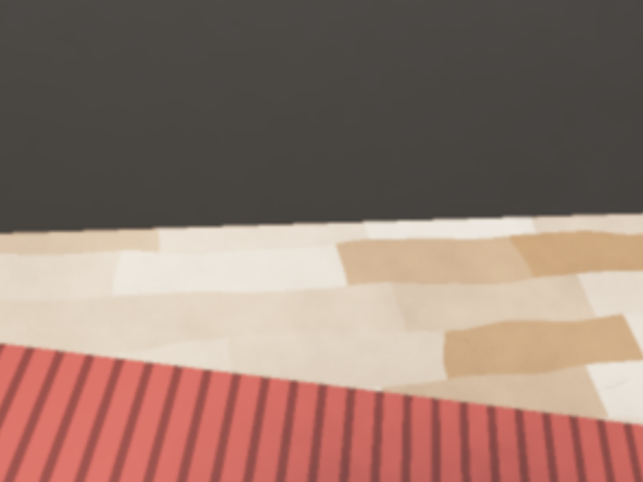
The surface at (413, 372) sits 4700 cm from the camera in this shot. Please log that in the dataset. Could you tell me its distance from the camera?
I think there's been a mix-up: it looks like 28.4 cm, not 4700 cm.
